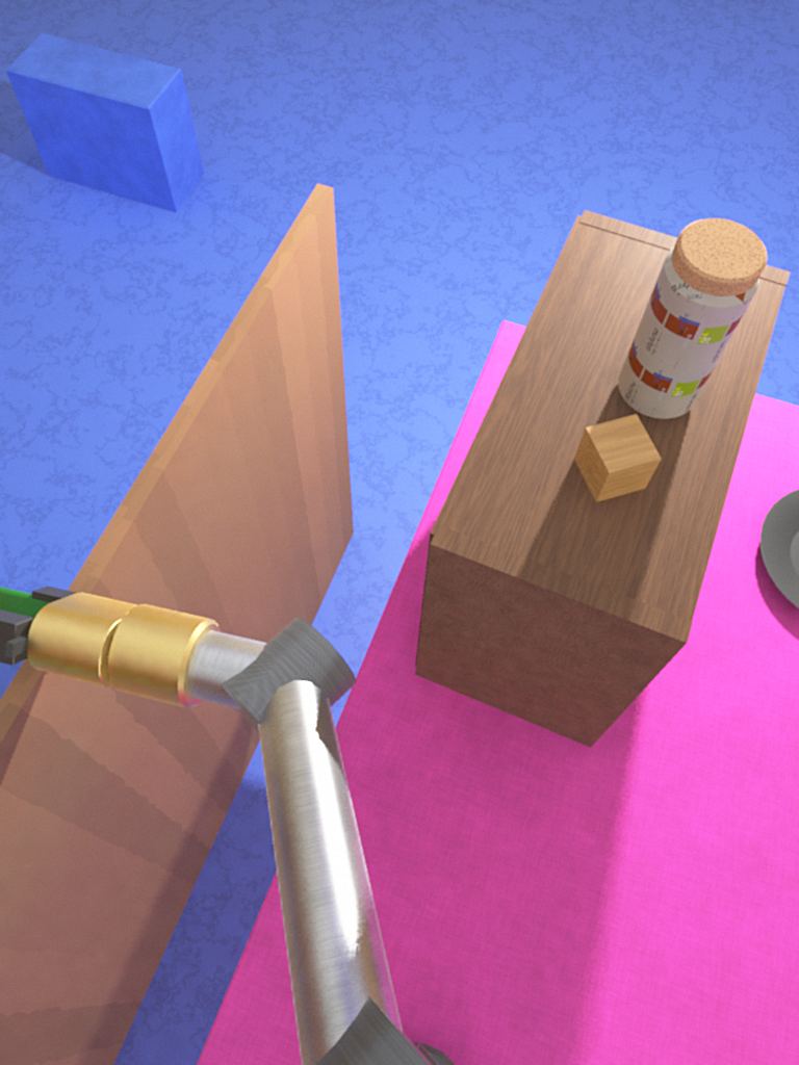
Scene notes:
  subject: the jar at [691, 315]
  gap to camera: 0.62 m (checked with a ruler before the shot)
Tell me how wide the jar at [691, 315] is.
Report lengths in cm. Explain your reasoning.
Distance = 62.0 cm (as stated)
Edge pixels: (650, 298), (729, 337)
Size in pixels = sqrt((729 - 650)^2 + (337 - 298)^2) = 88 px
Focal length ≈ 830 px
Physical size = distance * size in pixels / focal length = 62.0 * 88 / 830 = 6.6 cm
